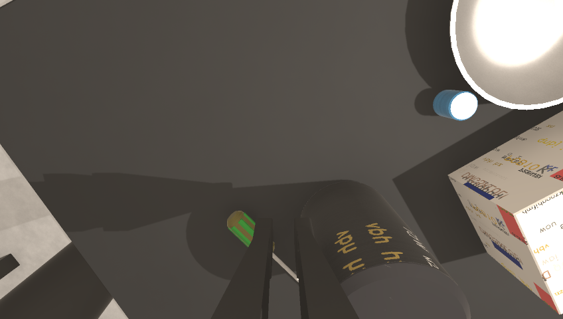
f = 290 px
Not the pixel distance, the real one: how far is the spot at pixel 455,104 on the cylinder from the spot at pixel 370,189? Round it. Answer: 8 cm
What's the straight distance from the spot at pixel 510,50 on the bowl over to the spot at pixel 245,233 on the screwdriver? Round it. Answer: 23 cm
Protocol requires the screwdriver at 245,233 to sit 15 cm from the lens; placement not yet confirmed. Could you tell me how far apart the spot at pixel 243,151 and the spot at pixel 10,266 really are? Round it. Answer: 135 cm
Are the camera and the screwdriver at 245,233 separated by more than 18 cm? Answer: Yep
